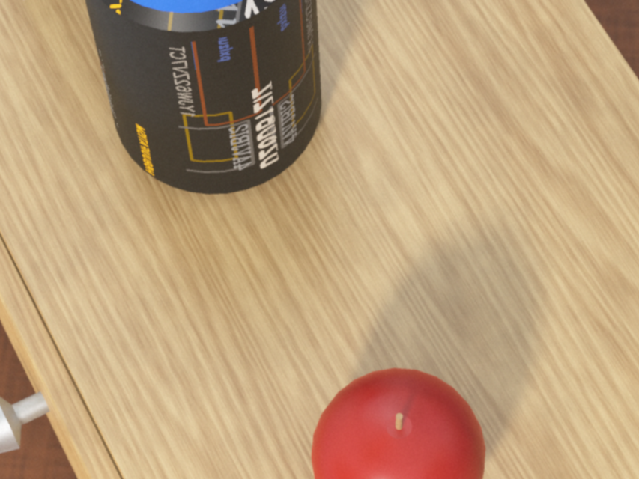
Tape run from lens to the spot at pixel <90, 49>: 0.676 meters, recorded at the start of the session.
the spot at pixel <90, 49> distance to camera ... 0.676 meters
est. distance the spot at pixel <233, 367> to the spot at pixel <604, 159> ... 0.139 meters
